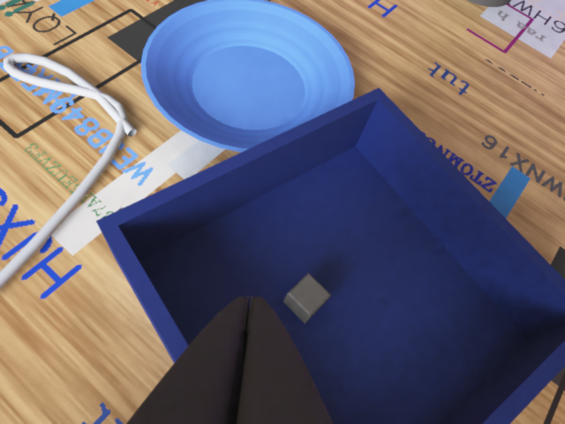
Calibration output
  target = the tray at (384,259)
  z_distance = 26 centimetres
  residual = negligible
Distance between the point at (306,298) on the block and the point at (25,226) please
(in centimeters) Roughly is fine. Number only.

16

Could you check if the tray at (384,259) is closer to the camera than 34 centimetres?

Yes.

